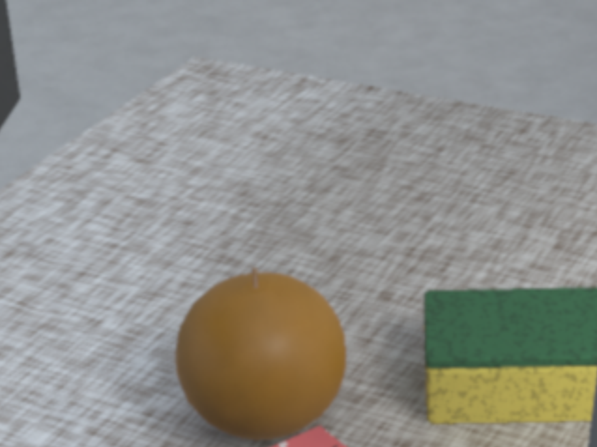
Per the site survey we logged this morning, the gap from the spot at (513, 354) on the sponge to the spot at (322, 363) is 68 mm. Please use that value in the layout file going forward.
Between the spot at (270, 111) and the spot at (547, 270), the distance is 210 mm.
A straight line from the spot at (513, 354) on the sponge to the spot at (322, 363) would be 68 mm long.
